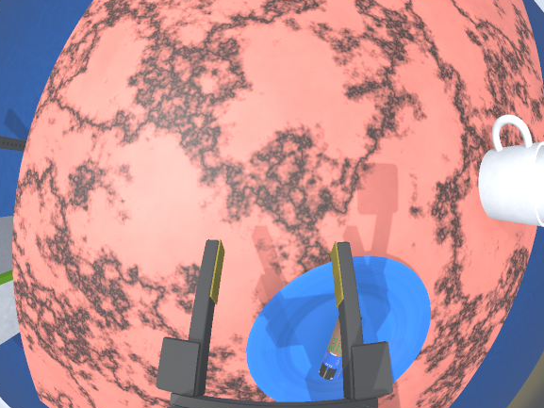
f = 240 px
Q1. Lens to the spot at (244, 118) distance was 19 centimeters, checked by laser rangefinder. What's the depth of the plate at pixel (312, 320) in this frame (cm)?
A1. 19.9 centimeters

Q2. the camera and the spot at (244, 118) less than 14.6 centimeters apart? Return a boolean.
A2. False

